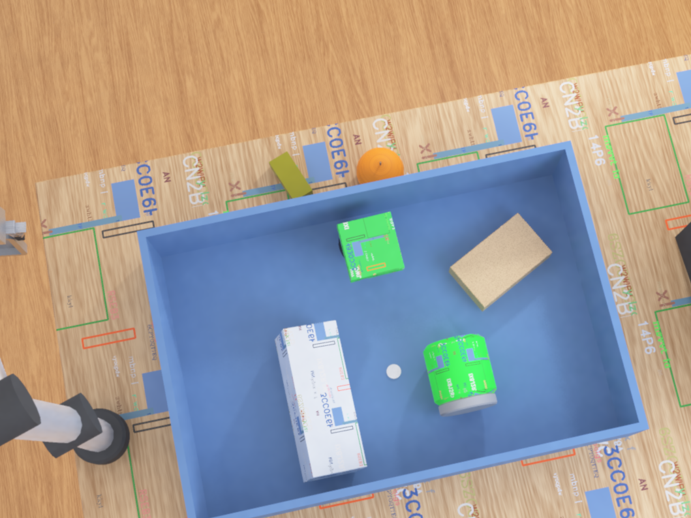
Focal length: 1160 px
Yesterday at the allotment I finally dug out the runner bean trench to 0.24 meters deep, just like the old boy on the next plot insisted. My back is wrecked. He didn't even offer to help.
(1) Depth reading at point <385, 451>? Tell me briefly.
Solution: The camera is separated from point <385, 451> by 1.6 meters.
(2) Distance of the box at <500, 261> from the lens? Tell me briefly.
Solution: In camera coordinates, the box at <500, 261> has a depth of 1.62 meters.
